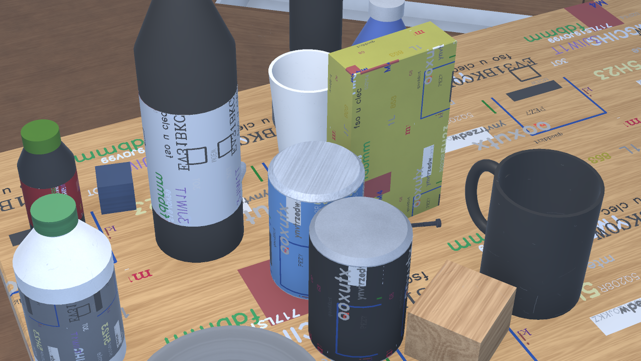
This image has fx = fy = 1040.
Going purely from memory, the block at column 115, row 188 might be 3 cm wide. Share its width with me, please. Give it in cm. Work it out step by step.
Distance ~ 90.2 cm
Edge pixels: (97, 190), (133, 185)
Apparent size = sqrt((133 - 97)**2 + (190 - 185)**2) = 36 px
Actual size = distance * apparent size / focal length = 90.2 * 36 / 1040 = 3.1 cm
